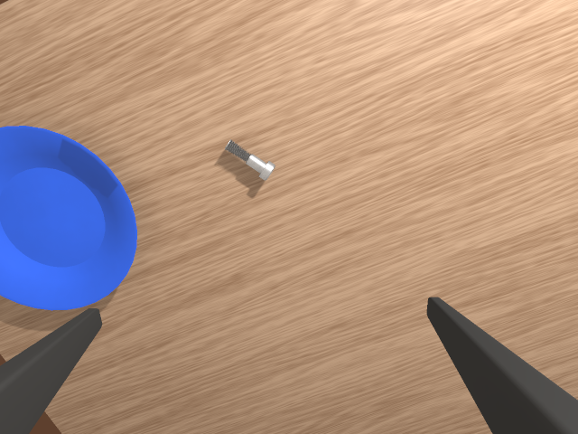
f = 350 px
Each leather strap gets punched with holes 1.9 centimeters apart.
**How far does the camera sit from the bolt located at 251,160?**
It's 33.2 centimeters away.

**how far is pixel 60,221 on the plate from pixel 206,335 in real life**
About 19.8 centimeters.

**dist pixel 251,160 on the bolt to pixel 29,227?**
About 24.3 centimeters apart.

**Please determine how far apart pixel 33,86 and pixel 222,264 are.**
Approximately 24.6 centimeters.

